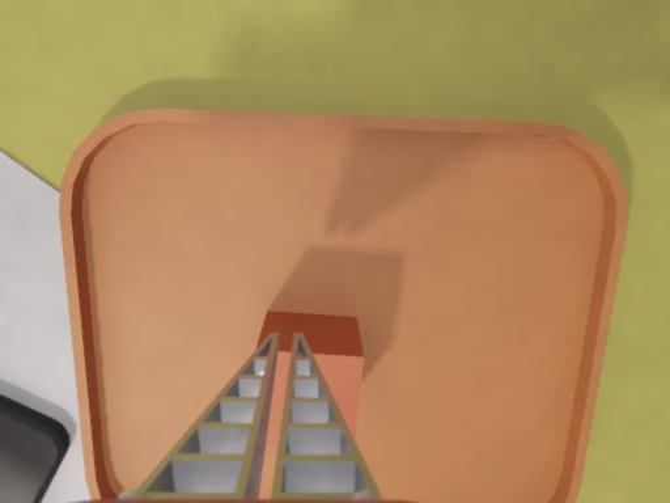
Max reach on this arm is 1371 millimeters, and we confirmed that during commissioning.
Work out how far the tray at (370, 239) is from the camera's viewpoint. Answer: 171 millimeters
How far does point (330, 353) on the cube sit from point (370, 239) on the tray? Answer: 43 millimeters
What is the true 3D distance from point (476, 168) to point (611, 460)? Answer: 131 millimeters
